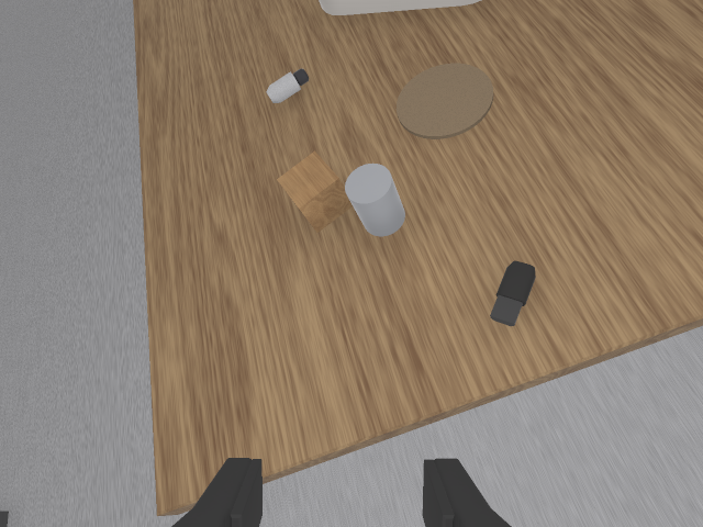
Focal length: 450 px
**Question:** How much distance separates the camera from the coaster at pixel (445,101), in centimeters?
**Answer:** 42.4 cm

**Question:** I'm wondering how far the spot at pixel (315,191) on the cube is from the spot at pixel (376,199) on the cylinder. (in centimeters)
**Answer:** 6.1 cm

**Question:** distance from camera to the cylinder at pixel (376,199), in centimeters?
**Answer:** 34 cm

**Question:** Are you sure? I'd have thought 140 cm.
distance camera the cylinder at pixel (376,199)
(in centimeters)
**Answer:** 34 cm

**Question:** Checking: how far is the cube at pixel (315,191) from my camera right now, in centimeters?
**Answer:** 37.4 cm

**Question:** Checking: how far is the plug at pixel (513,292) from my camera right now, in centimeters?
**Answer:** 31.7 cm

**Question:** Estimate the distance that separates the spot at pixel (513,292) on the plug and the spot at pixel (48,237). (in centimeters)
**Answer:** 218.7 cm

